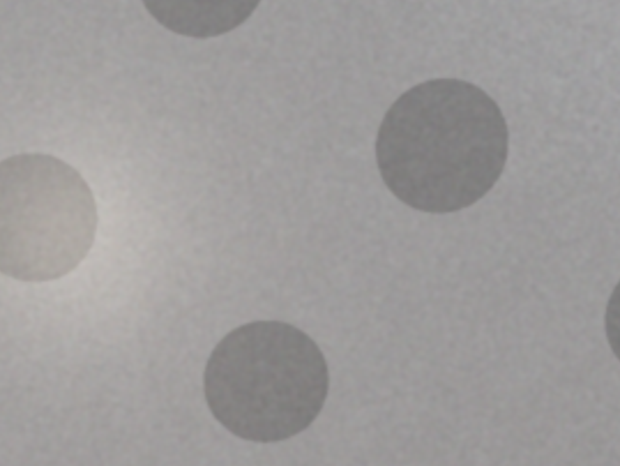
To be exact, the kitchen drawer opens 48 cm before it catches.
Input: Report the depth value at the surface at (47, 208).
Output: About 15.9 cm.
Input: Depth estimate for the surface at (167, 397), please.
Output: About 16.3 cm.
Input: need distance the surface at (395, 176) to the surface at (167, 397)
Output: About 6 cm.
